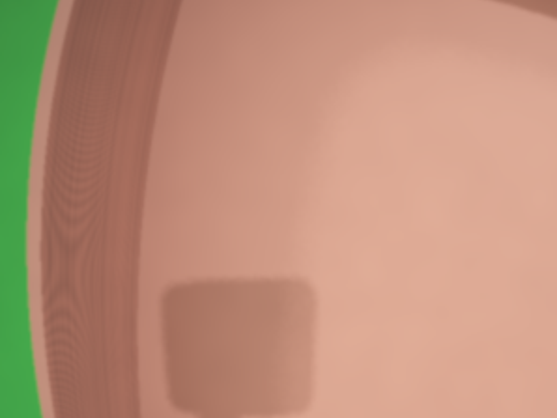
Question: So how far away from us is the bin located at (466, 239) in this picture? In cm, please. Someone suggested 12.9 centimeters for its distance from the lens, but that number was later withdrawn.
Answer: 13.2

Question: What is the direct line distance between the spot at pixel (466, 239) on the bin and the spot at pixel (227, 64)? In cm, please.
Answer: 9.3

